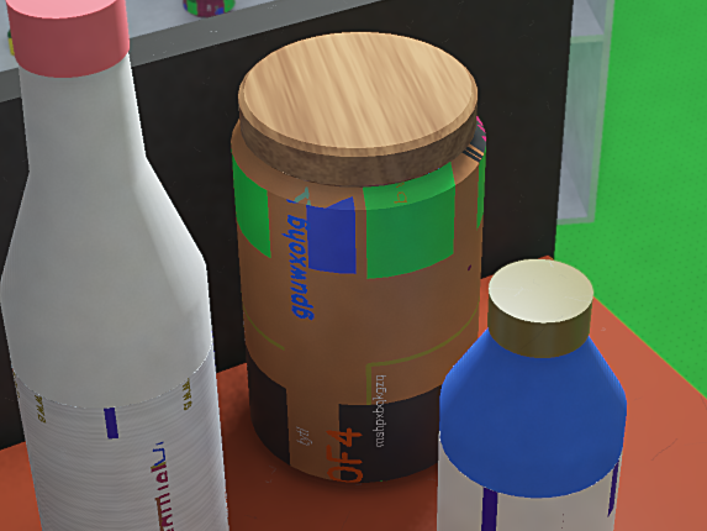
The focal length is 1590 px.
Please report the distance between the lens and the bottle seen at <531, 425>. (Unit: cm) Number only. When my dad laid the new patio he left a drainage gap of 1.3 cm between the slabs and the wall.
46

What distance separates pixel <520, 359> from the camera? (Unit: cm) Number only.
45.8

